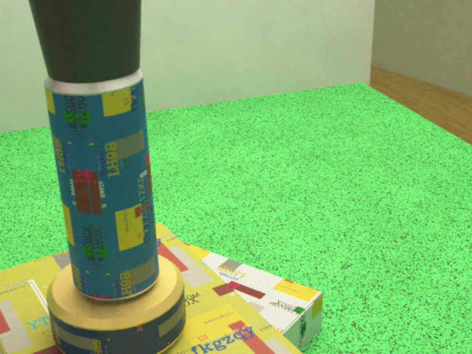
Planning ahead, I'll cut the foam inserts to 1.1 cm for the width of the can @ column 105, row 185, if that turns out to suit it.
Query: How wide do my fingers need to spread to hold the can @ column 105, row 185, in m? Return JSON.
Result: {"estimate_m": 0.051}
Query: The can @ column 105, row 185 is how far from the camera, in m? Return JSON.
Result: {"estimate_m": 0.367}
